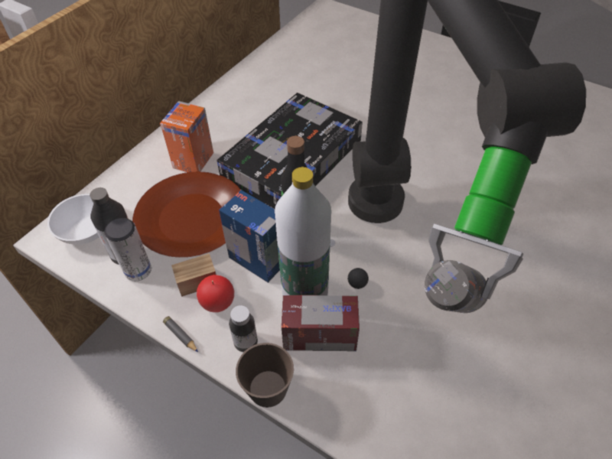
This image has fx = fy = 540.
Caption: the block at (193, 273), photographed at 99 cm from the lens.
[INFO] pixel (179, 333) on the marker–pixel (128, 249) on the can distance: 17 cm.
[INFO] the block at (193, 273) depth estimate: 99 cm.
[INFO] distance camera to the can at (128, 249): 96 cm.
